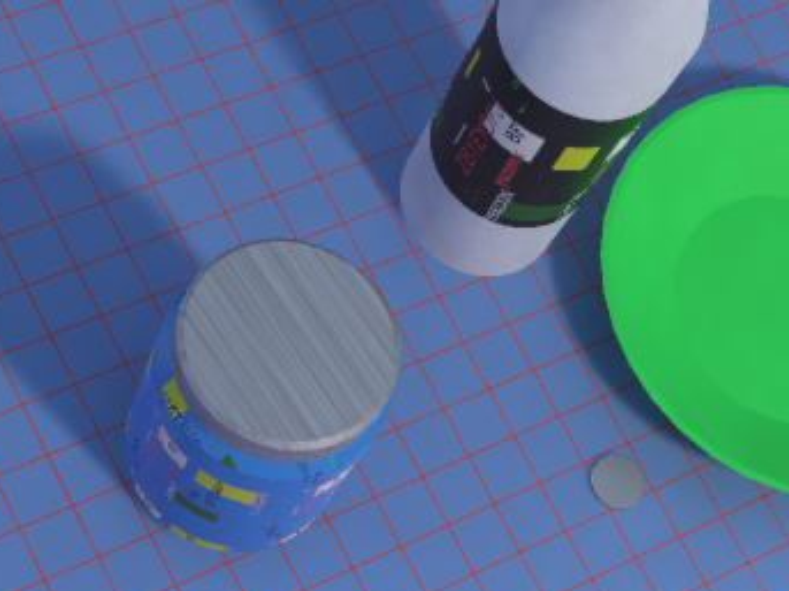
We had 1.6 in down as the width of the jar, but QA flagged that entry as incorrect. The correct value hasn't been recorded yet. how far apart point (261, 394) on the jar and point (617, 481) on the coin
About 7 in
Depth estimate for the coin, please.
About 27.3 in
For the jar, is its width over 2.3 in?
Yes
